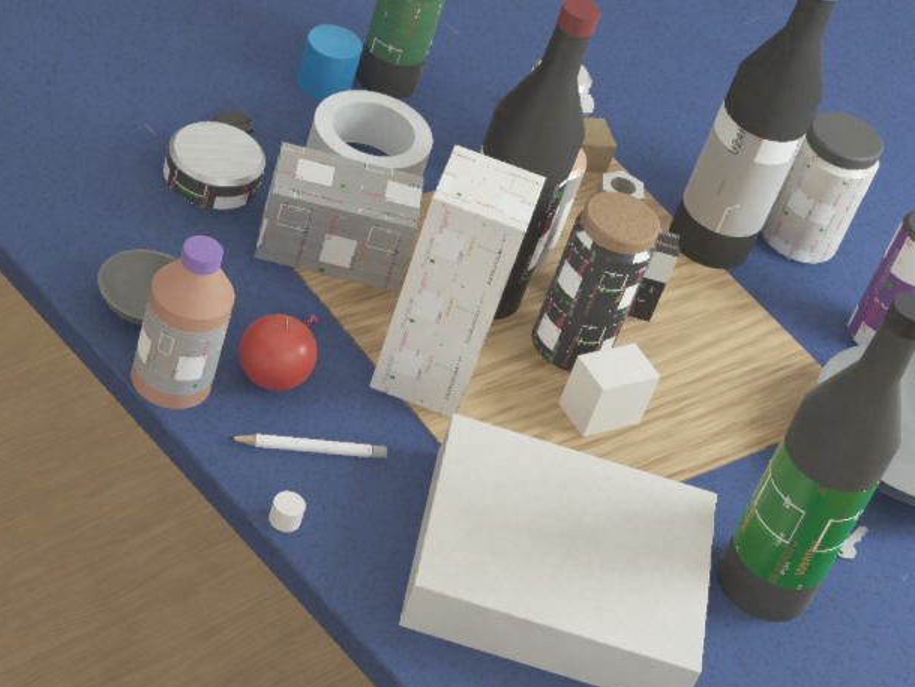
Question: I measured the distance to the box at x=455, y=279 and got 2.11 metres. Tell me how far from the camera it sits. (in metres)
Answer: 2.11 metres

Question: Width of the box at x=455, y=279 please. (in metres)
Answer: 0.09 metres

